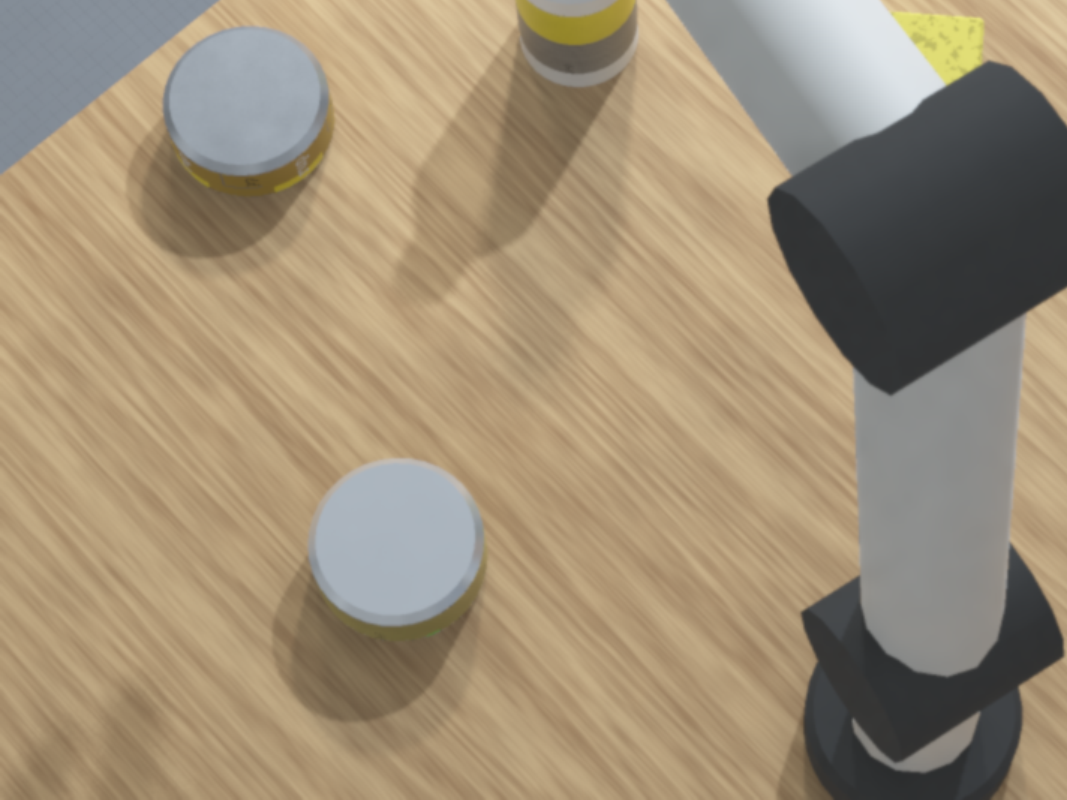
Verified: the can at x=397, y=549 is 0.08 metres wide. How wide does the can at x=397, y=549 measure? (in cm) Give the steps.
True span ≈ 8.0 cm, as given
There's nothing to calculate: the width is 8.0 cm.
